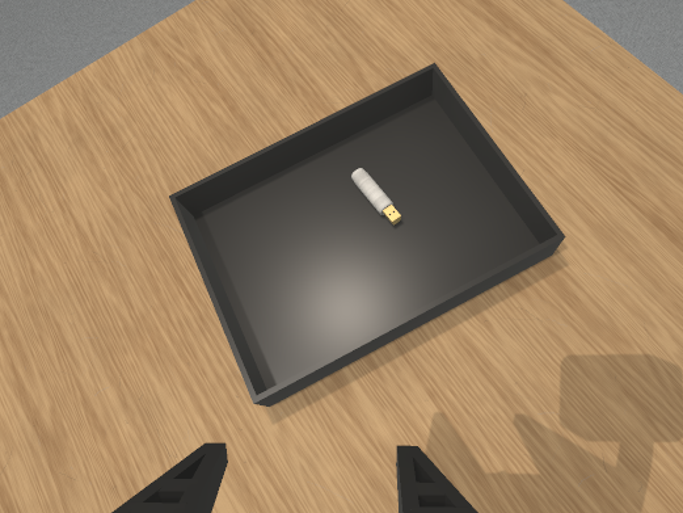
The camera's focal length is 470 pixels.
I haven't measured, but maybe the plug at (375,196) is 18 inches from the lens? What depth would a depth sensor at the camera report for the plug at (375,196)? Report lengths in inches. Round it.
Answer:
~14 inches
